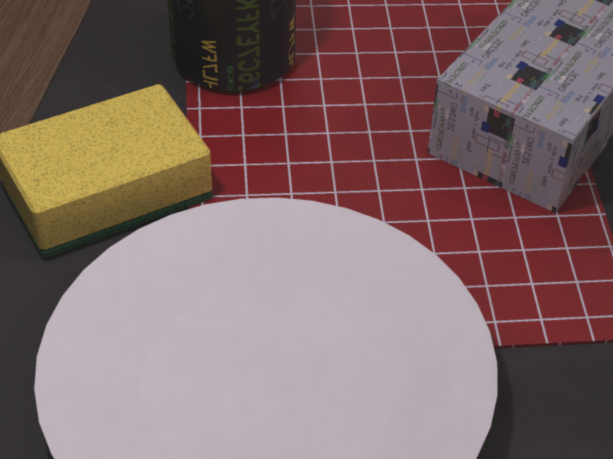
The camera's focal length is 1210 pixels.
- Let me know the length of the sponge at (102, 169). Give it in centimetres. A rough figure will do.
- Approximately 12 cm.
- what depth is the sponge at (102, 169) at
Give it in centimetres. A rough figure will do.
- Approximately 71 cm.
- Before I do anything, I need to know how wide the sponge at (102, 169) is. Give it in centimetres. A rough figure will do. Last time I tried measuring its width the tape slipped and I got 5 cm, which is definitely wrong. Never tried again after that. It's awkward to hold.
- Approximately 8 cm.
